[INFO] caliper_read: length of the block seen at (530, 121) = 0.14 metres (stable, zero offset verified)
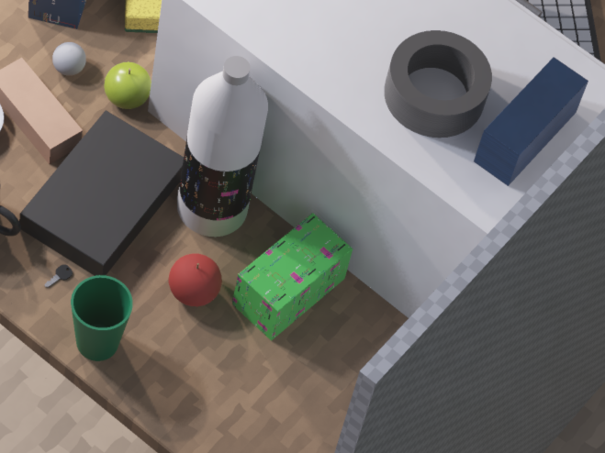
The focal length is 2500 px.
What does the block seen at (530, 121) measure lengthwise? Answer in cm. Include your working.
Real span ≈ 14.0 cm (your figure)
So the length is 14.0 cm.
